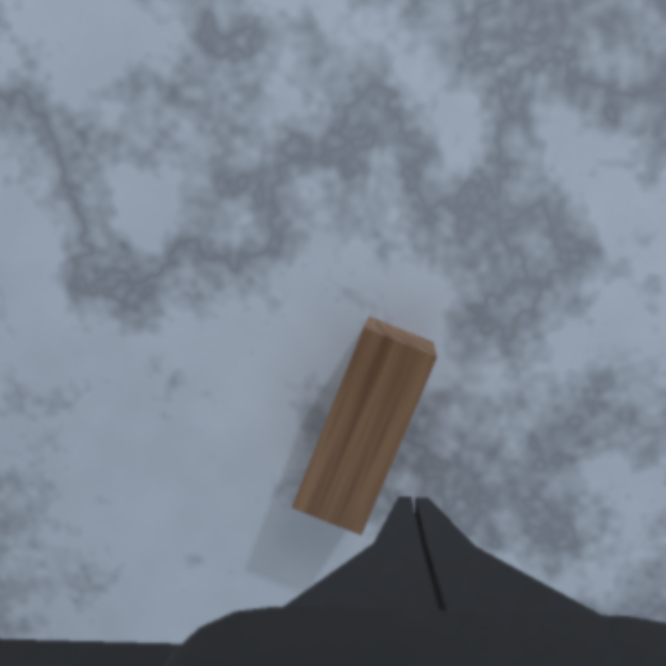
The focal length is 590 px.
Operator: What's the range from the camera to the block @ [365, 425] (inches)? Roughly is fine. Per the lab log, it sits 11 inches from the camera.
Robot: 11 inches.
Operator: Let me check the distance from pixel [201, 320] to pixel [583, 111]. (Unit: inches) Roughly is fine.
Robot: 9 inches.
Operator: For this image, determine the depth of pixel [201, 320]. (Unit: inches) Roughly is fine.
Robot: 13 inches.
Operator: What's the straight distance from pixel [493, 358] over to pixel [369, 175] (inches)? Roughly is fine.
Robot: 5 inches.
